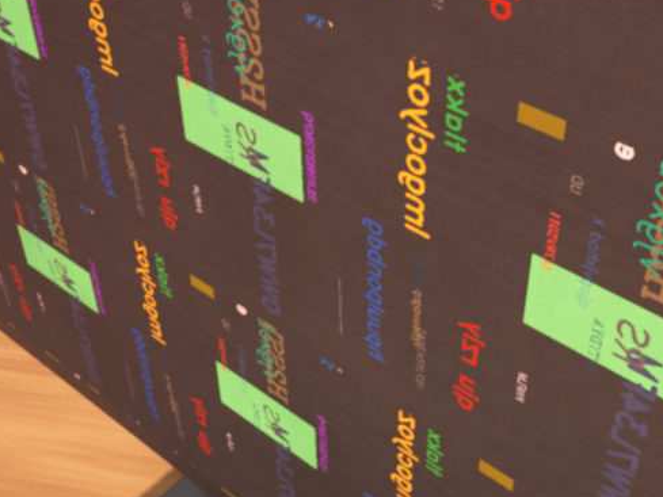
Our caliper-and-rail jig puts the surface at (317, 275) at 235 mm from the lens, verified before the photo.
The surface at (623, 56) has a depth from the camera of 150 mm.
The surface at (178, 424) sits 335 mm from the camera.
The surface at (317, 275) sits 235 mm from the camera.
